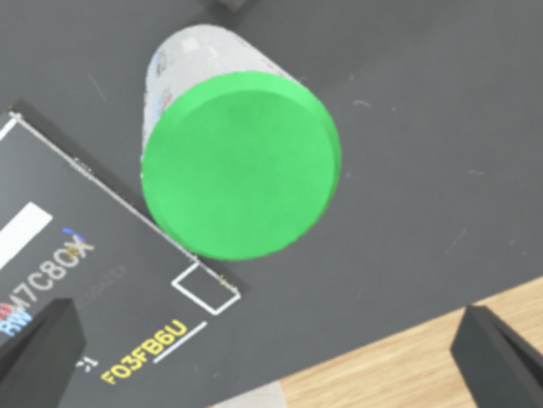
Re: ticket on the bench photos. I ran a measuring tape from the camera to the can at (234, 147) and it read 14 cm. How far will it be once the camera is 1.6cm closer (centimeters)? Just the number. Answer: 12.4
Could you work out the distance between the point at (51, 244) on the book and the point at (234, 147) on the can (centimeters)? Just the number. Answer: 20.7
